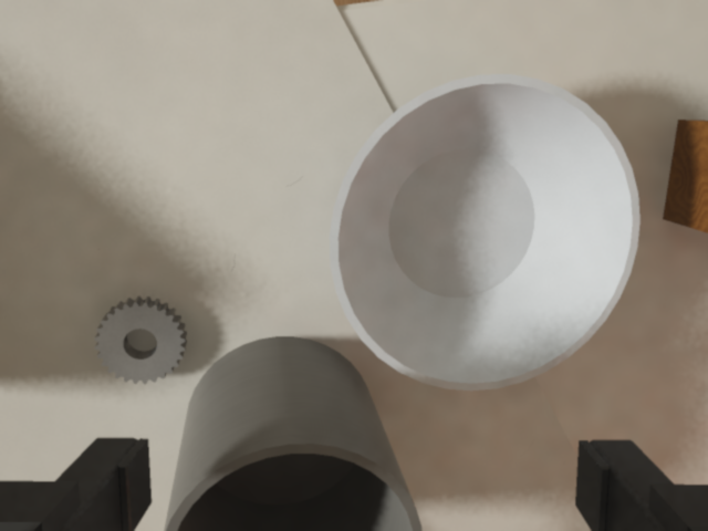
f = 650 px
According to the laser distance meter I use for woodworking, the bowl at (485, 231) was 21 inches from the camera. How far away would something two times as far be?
That would be 42 inches.
